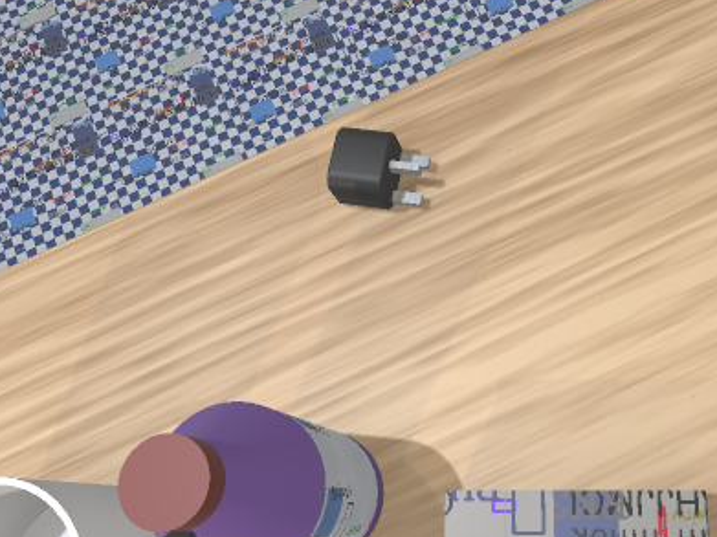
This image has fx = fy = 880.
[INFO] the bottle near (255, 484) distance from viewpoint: 31.3cm
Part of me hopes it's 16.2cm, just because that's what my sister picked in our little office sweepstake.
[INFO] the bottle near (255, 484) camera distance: 31.3cm
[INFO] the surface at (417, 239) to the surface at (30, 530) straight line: 24.9cm
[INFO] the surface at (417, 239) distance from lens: 48.2cm
